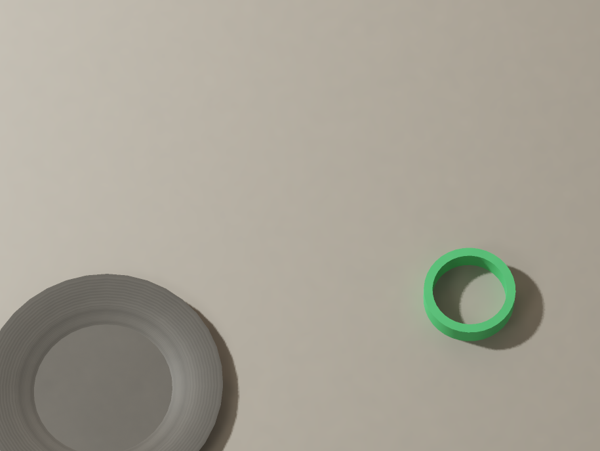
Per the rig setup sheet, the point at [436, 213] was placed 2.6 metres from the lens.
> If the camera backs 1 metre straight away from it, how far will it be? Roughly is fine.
That comes to 3.6 metres.
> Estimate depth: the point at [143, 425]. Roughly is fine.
The camera is 2.5 metres from the point at [143, 425].
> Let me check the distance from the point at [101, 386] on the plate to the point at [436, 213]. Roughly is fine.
It comes to 0.4 metres.
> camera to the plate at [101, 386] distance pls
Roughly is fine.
The camera is 2.5 metres from the plate at [101, 386].
